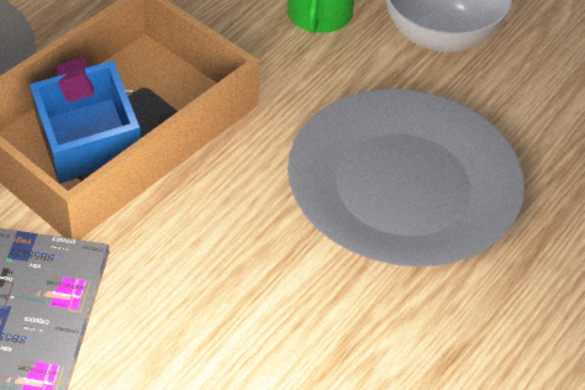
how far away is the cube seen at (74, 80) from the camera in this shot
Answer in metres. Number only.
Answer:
1.42
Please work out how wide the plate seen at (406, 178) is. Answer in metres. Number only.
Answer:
0.26
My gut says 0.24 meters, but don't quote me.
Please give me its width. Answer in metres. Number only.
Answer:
0.26
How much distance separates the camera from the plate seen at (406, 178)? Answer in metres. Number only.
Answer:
1.42
